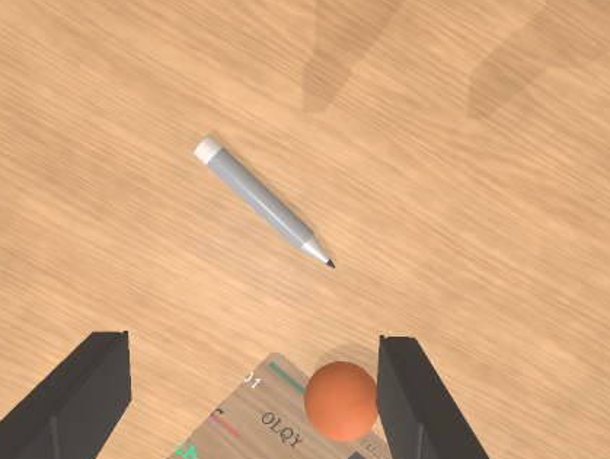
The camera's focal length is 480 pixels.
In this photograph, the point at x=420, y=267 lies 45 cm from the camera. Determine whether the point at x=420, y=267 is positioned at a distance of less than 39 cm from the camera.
no
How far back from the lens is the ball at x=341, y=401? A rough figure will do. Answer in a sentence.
That's 41 cm.
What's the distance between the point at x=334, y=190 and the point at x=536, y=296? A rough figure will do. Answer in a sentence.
It comes to 21 cm.
